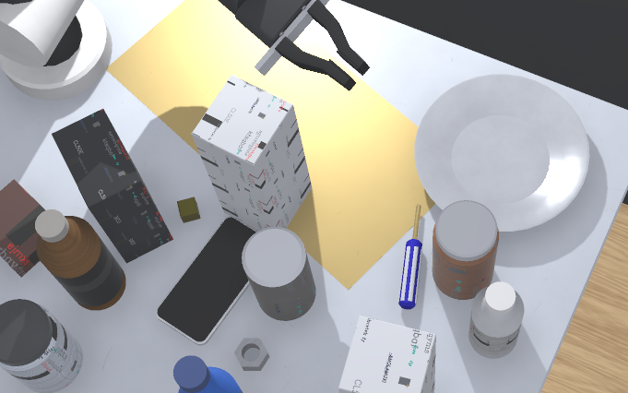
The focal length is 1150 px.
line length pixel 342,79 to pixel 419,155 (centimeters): 22
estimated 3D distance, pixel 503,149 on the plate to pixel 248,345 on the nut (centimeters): 37
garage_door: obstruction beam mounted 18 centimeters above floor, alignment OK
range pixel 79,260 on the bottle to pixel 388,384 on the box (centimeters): 36
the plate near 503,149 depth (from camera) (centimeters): 133
